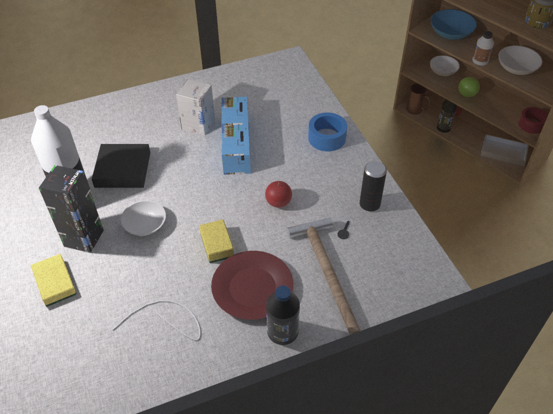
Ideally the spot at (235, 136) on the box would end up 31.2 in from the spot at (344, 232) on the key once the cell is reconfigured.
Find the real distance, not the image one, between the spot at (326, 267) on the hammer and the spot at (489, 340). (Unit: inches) Around 16 in, point to point.
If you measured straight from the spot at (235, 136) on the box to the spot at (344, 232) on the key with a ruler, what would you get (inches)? Estimated: 15.3 in.
